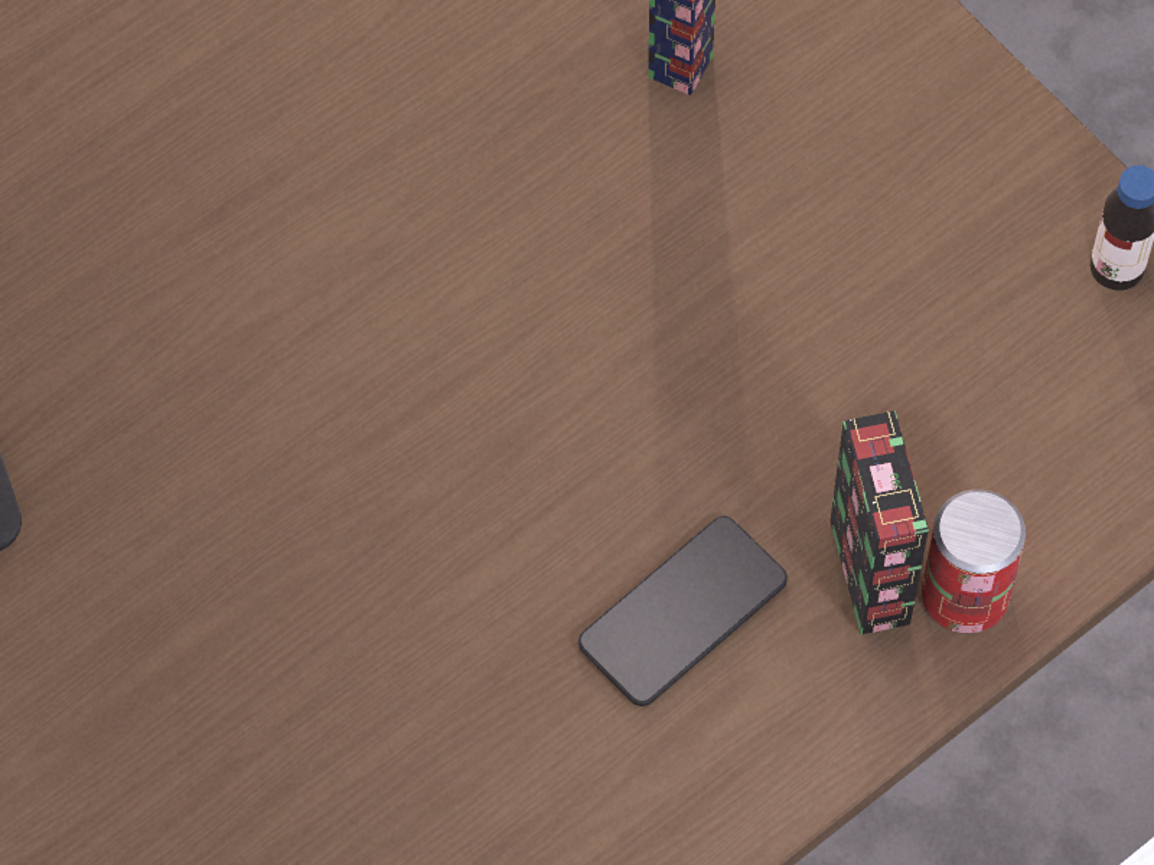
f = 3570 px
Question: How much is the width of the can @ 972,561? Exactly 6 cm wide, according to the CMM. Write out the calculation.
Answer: Physical size = 6.0 cm (as stated)
No estimate is needed, so the answer is 6.0 cm.
